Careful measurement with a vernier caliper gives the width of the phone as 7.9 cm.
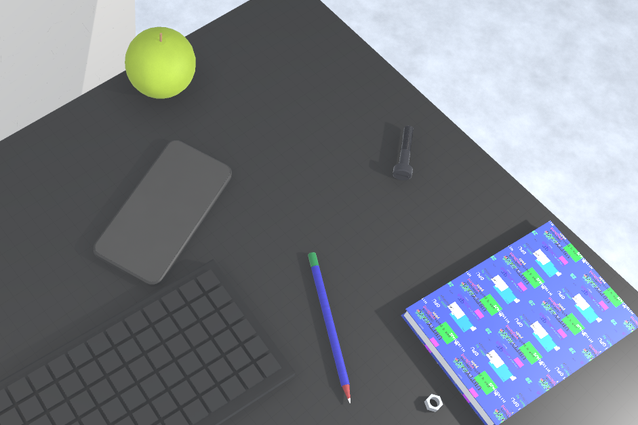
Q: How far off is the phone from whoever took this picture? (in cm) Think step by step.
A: True span = 7.9 cm (as stated)
Edges: (132, 191), (194, 232)
Span in the image = sqrt((194 - 132)**2 + (232 - 191)**2) = 74 px
Focal length ~ 810 px
Depth = focal length * true span / span in the image = 810 * 7.9 / 74 = 86.5 cm
